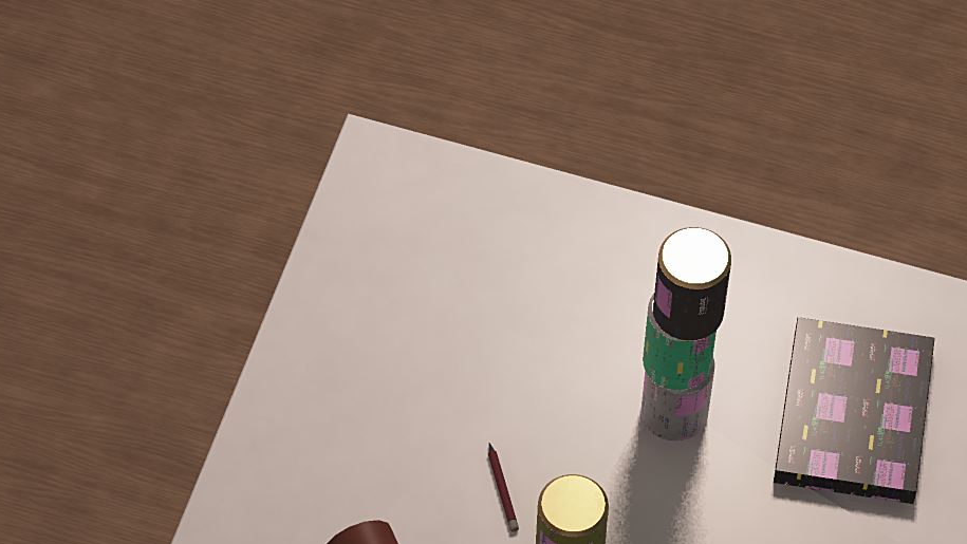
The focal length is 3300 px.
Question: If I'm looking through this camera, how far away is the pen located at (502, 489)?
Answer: Its depth is about 3.57 meters.

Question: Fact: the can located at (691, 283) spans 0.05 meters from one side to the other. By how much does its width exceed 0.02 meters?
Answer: It works out to 0.03 meters.

